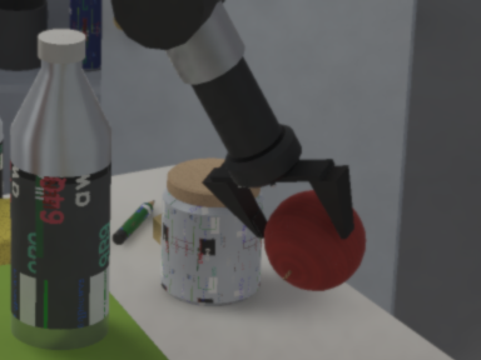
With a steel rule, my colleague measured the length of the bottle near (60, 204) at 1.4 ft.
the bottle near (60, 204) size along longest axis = 1.4 ft
